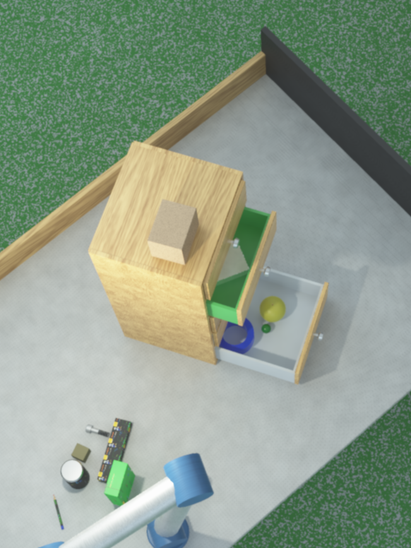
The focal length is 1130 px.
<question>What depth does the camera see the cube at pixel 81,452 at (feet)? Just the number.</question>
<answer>10.8</answer>
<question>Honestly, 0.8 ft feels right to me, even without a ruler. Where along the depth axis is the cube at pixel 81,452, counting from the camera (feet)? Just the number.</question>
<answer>10.8</answer>
